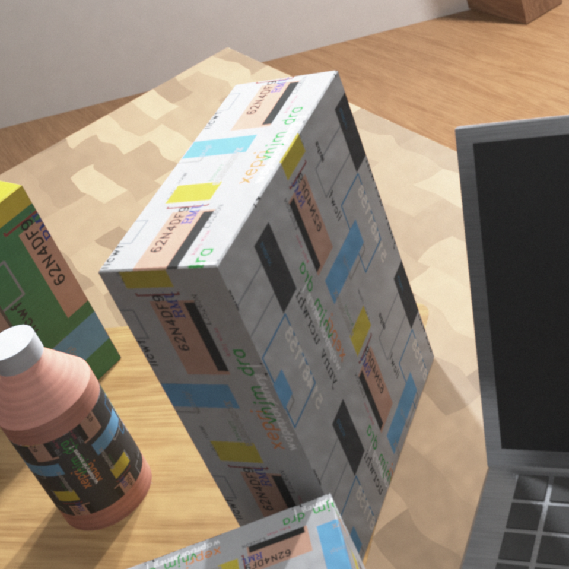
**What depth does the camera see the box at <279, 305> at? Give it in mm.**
The distance from the camera to the box at <279, 305> is 471 millimetres.

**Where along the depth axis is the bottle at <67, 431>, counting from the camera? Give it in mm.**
Seen from the camera, the bottle at <67, 431> lies at a depth of 589 millimetres.

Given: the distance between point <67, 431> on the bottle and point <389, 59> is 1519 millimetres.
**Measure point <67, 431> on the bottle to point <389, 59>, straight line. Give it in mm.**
From point <67, 431> on the bottle to point <389, 59> it is 1519 millimetres.

